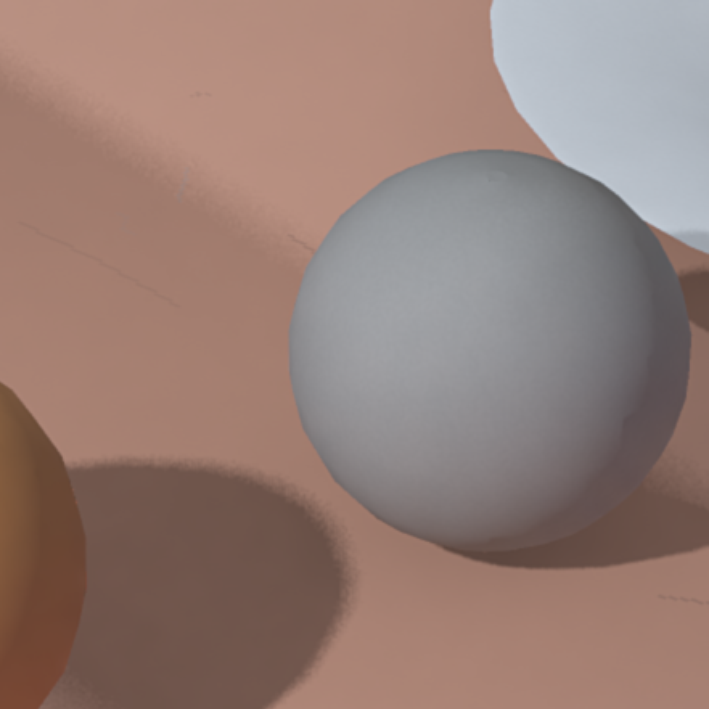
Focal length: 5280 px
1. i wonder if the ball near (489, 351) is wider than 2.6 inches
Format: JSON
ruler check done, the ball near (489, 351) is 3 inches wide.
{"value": true}
